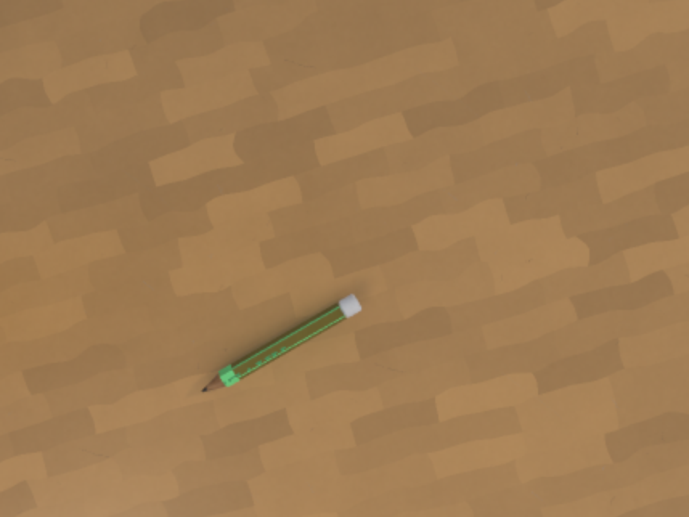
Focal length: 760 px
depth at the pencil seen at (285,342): 40.8 cm
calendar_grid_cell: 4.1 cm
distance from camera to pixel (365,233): 41.6 cm
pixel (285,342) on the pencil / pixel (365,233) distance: 7.4 cm
